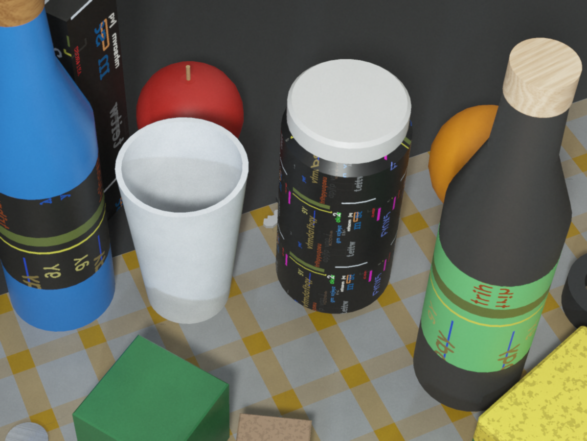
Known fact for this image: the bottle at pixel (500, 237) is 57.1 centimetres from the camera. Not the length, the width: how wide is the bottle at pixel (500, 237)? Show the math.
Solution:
Distance = 57.1 cm (your figure)
Opposite edges: (443, 204), (564, 243)
Apparent size = sqrt((564 - 443)^2 + (243 - 204)^2) = 127 px
Focal length: about 1260 px
Physical size = distance * apparent size / focal length = 57.1 * 127 / 1260 = 5.8 cm
